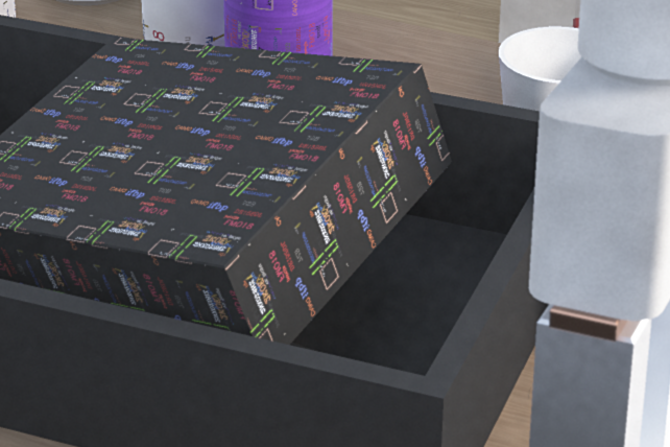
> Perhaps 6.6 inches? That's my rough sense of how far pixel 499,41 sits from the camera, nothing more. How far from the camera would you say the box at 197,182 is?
Roughly 33.6 inches
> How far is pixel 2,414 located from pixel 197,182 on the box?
Roughly 5.5 inches
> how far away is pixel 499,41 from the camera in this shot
Roughly 105 inches
